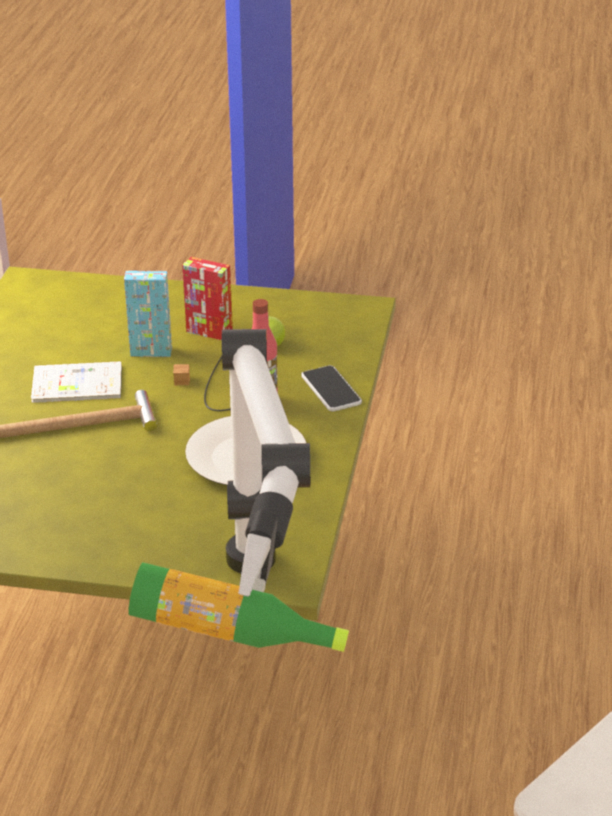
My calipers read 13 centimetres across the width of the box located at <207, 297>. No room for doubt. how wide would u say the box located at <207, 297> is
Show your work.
Real size ≈ 13.0 cm, as given
There's nothing to calculate: the width is 13.0 cm.
